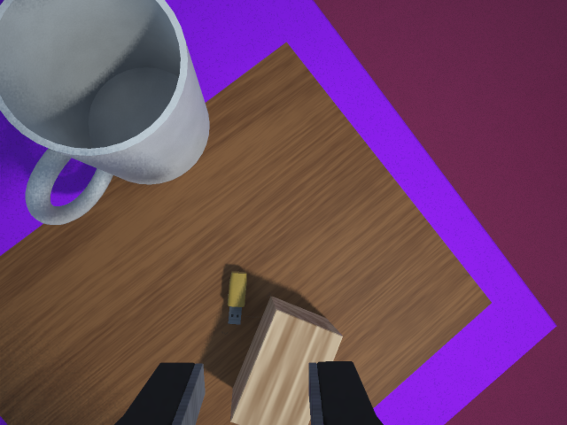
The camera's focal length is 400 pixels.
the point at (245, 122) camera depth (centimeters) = 28.2
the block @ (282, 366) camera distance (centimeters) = 22.9
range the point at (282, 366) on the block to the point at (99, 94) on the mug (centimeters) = 21
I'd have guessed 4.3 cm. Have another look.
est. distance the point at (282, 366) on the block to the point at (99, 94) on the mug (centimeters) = 21
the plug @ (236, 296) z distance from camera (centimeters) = 26.3
